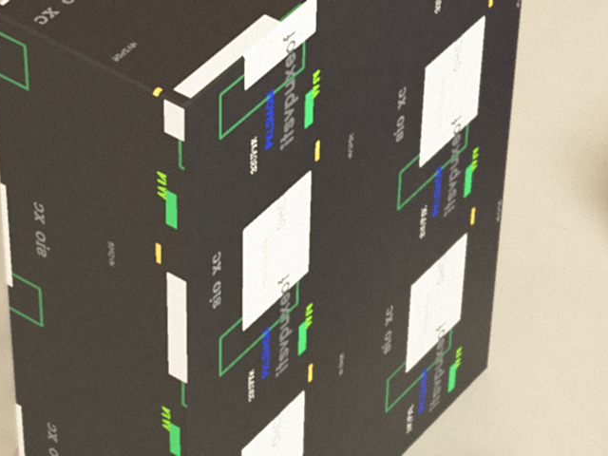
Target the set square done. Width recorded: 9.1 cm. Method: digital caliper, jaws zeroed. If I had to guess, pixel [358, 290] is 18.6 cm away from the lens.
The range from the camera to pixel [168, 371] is 75.1 cm.
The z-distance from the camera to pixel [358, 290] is 81.8 cm.
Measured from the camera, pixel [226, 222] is 72.8 cm away.
